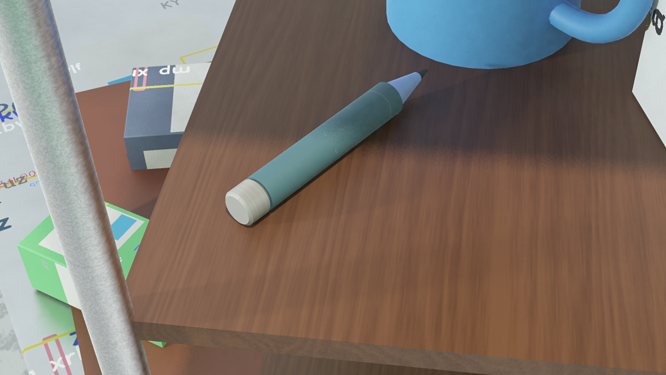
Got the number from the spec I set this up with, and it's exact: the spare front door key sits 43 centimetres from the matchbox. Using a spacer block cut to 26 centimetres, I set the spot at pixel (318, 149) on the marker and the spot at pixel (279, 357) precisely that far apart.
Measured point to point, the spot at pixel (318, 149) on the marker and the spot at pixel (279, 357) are 26 centimetres apart.
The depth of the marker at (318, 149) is 36.4 centimetres.
